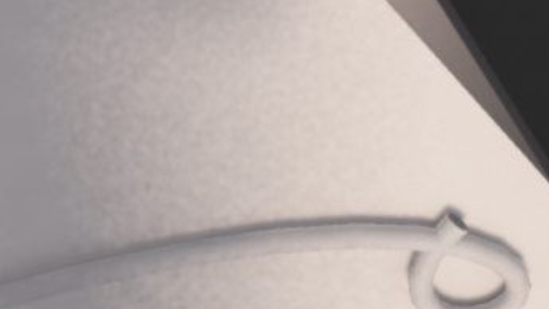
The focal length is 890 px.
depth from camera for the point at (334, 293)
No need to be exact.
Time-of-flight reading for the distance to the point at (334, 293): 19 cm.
19 cm
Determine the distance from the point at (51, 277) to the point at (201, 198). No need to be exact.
about 4 cm
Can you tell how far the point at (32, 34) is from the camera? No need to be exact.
about 16 cm
